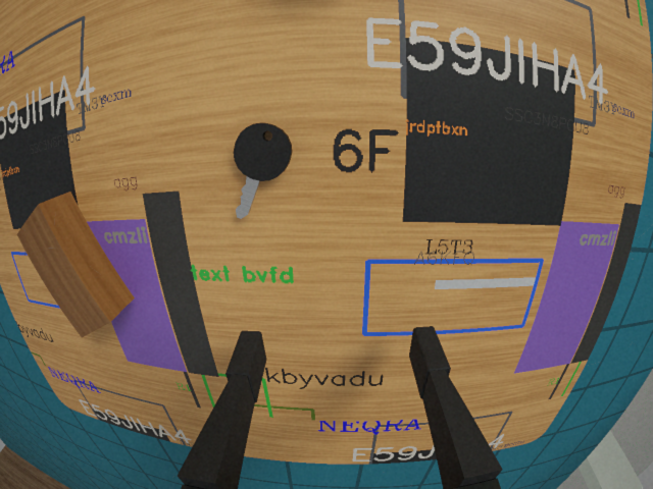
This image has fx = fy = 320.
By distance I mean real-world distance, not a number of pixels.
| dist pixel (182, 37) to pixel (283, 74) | 2 inches |
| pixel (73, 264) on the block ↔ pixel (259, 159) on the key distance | 4.2 inches |
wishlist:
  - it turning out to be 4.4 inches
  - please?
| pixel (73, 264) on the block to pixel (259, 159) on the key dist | 4.2 inches |
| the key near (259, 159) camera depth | 4.7 inches |
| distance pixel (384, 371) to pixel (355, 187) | 4 inches |
